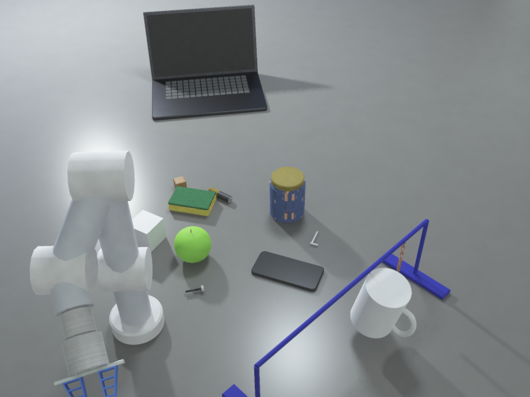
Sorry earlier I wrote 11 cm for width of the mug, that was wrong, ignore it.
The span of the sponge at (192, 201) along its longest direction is 10.9 cm.
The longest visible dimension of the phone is 14.9 cm.
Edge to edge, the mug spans 10.7 cm.
